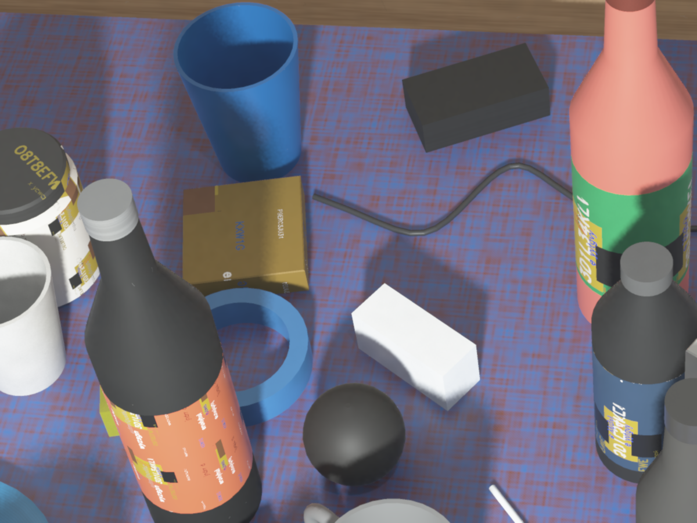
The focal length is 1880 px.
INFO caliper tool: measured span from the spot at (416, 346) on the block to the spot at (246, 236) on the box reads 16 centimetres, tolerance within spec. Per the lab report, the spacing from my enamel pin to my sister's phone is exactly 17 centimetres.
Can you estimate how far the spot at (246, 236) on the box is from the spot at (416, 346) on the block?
16 centimetres.
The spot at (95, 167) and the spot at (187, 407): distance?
35.9 centimetres.
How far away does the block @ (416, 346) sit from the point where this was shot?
116.3 centimetres.
